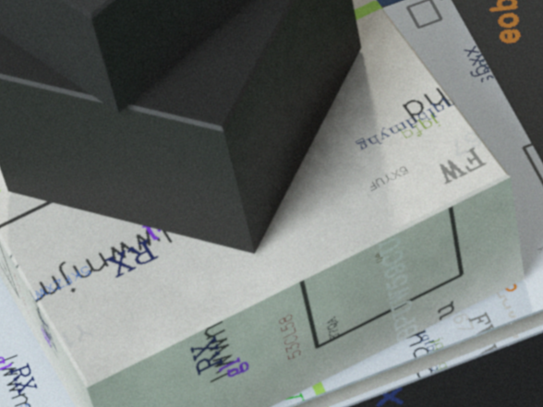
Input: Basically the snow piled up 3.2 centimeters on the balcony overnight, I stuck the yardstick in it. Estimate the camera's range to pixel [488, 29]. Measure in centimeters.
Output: Roughly 83.4 centimeters
